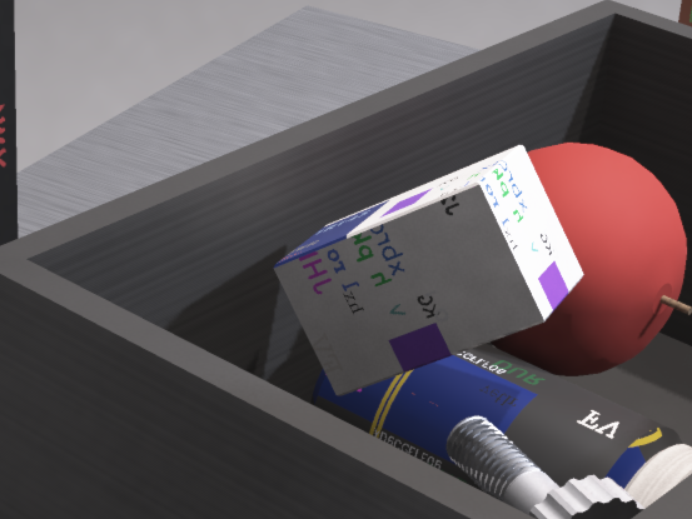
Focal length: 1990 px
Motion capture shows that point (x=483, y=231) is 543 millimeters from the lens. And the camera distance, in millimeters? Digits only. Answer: 543
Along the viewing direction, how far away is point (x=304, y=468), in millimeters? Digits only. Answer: 462
